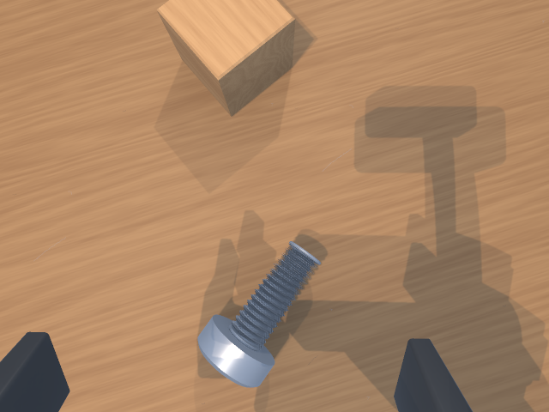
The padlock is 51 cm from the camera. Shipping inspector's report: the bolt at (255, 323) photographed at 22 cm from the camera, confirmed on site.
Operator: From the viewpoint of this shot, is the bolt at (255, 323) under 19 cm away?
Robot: no
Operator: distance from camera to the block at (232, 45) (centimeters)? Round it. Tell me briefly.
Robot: The depth is 22 cm.
